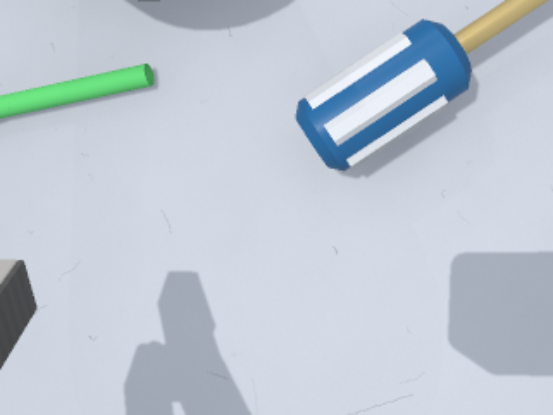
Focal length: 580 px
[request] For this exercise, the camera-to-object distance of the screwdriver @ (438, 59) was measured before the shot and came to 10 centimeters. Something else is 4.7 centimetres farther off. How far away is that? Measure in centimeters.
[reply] 14.7 centimetres
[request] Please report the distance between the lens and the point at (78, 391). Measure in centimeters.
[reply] roughly 12.7 centimetres
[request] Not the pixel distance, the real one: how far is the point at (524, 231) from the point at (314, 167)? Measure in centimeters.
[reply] roughly 4.3 centimetres
